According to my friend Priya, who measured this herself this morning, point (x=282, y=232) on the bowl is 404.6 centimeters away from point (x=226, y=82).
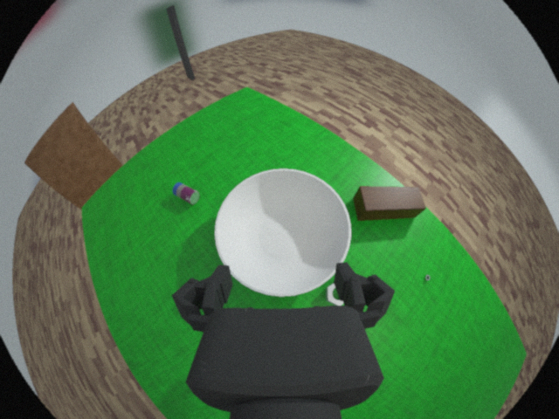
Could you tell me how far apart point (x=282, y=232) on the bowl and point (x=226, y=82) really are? You said it's 404.6 centimeters.
